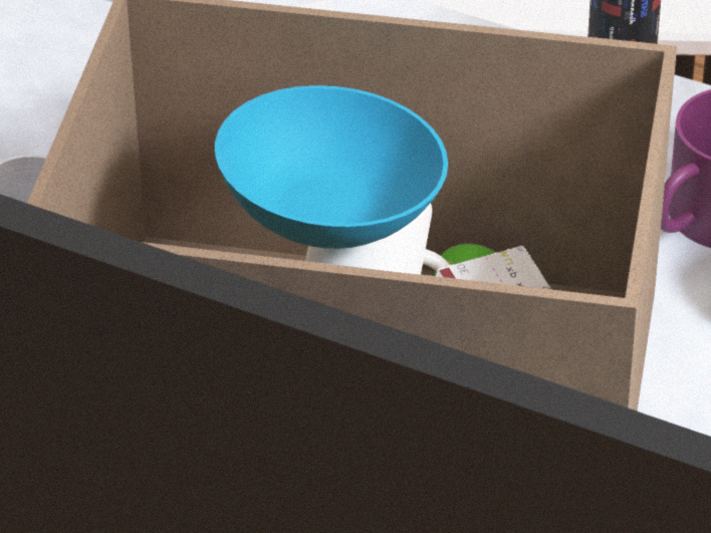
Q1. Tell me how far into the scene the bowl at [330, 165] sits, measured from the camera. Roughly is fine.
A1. The bowl at [330, 165] sits about 1.8 meters away.

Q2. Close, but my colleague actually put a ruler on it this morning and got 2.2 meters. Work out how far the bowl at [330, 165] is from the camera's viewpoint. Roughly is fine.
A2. From what you told me, 2.2 meters.

